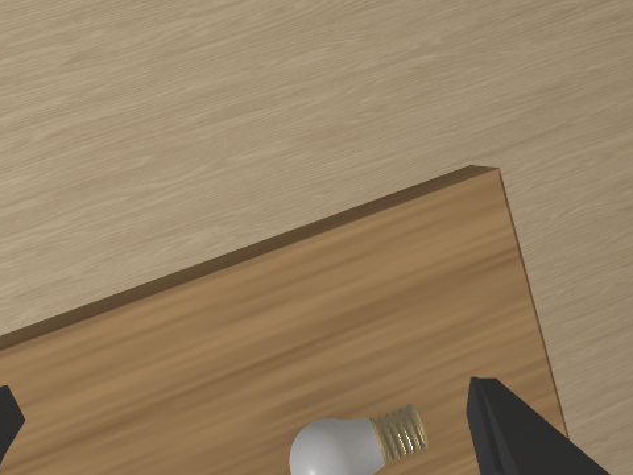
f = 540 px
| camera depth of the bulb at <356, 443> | 19 cm |
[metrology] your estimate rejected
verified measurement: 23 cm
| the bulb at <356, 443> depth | 23 cm |
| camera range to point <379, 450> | 23 cm |
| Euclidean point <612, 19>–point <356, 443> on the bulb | 151 cm |
